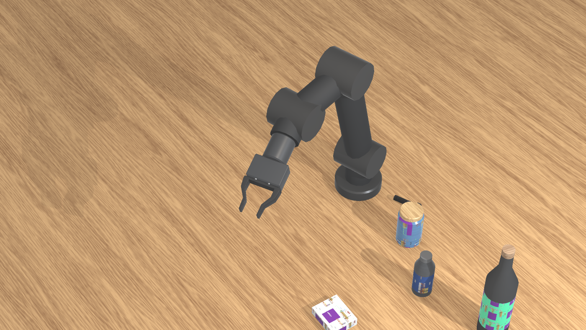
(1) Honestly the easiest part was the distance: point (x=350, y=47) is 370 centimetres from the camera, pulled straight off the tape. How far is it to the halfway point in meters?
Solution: 1.85 meters
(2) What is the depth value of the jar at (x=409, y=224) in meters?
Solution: Around 3.05 meters
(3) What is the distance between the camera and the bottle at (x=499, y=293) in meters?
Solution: Around 2.78 meters
